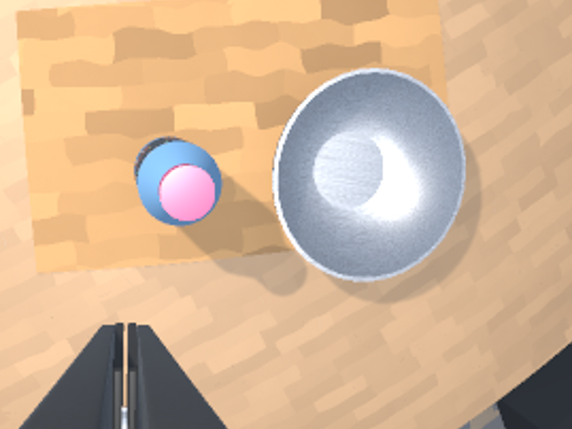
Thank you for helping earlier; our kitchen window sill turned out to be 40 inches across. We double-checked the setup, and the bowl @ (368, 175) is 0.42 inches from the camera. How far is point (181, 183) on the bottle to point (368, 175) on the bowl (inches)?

8.3 inches

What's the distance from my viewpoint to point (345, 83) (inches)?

17.7 inches

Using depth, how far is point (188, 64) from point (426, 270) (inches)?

10.5 inches

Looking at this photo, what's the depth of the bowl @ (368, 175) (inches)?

0.42 inches can't be right. It looks like about 19.7 inches.

